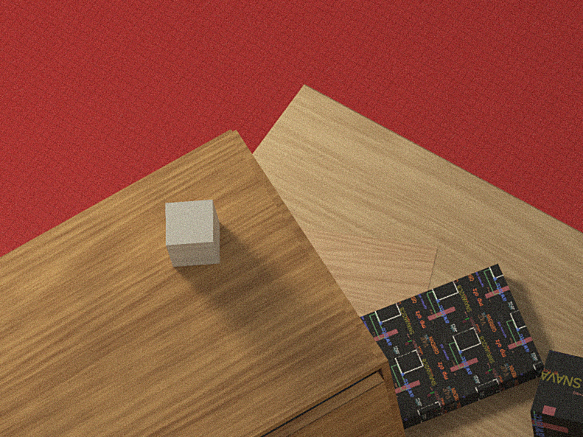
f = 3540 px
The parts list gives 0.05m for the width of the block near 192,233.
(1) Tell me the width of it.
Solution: 0.05m
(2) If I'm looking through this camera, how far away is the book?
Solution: 3.83m
